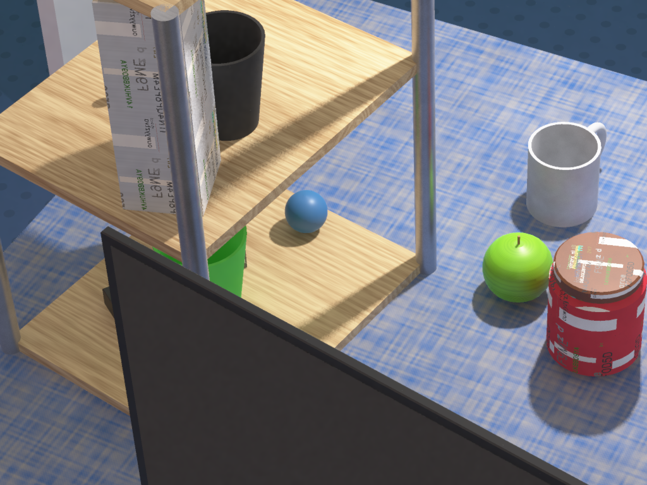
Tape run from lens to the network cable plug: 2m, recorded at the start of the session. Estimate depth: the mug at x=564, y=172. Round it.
The mug at x=564, y=172 has a depth from the camera of 2m.

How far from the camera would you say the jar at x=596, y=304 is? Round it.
The jar at x=596, y=304 has a depth from the camera of 1.9m.

